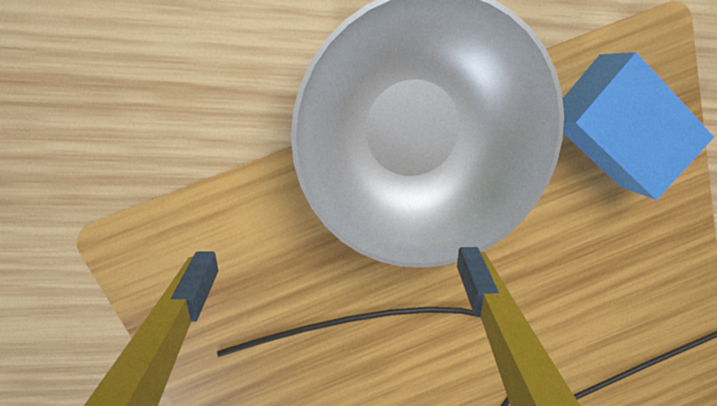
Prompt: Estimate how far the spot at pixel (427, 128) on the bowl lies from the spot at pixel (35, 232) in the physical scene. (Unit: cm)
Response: 27.8cm

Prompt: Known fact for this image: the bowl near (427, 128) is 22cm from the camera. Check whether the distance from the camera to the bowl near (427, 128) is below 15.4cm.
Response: no

